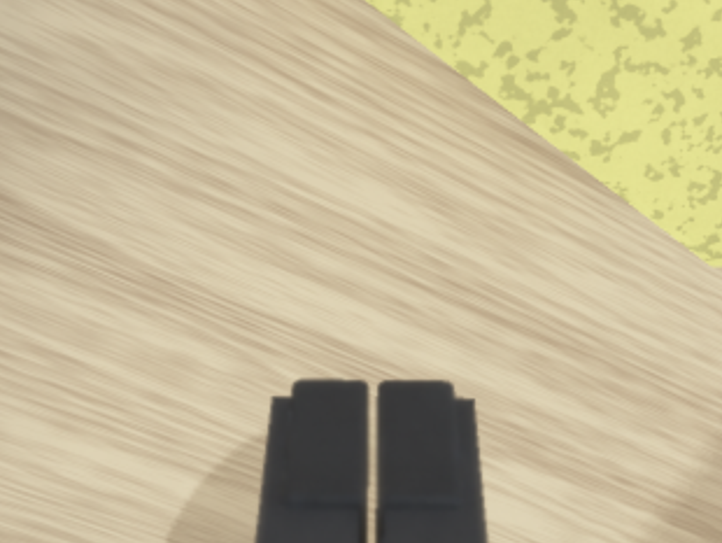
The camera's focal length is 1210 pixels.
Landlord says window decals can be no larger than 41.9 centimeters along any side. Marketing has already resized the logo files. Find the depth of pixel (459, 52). Around 20 centimeters
